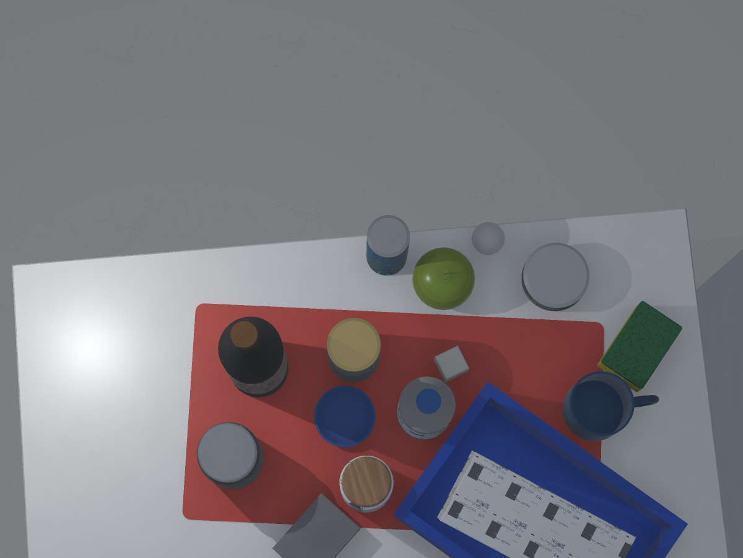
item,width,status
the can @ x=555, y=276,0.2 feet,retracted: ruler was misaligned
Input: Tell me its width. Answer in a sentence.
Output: The can @ x=555, y=276 has a width of 0.3 feet.
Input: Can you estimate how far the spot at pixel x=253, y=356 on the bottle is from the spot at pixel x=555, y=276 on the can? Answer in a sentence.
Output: The Euclidean distance from the spot at pixel x=555, y=276 on the can to the spot at pixel x=253, y=356 on the bottle measures 1.5 feet.
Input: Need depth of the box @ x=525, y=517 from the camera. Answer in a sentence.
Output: The distance between the lens and the box @ x=525, y=517 is 6.9 feet.
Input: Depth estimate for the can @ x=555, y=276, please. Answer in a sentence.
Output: The can @ x=555, y=276 is at a depth of 7.3 feet.
